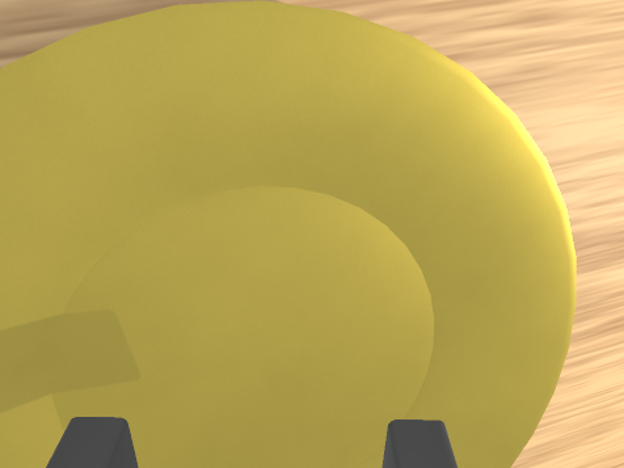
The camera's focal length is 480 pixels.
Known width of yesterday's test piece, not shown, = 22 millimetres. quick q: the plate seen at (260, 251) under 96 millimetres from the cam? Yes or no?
No

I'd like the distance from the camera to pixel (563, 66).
156 millimetres

